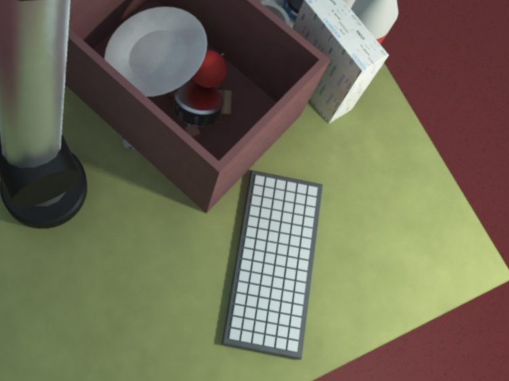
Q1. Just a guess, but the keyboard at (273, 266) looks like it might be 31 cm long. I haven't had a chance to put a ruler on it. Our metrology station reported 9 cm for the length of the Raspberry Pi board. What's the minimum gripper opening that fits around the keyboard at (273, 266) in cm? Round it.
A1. roughly 13 cm

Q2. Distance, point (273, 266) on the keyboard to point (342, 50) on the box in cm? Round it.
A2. roughly 38 cm

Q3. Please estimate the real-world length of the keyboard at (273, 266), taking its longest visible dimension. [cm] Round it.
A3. roughly 30 cm

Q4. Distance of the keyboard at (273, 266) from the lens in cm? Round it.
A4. roughly 116 cm

